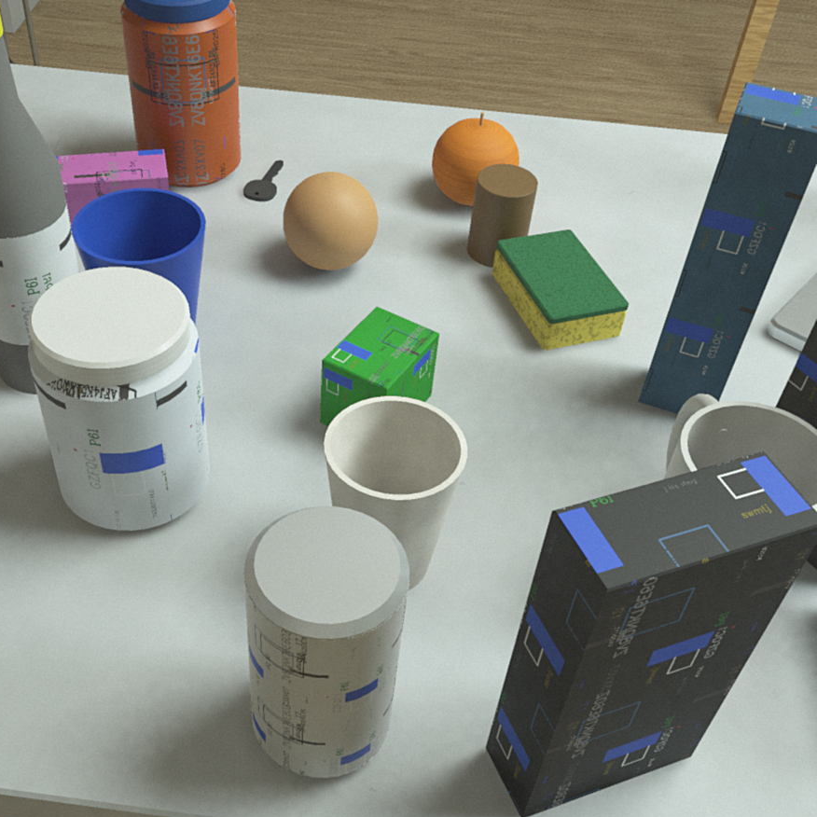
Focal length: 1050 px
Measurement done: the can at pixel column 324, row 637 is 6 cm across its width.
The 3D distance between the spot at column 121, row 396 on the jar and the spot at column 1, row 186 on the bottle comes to 14 cm.
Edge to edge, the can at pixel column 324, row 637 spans 6 cm.
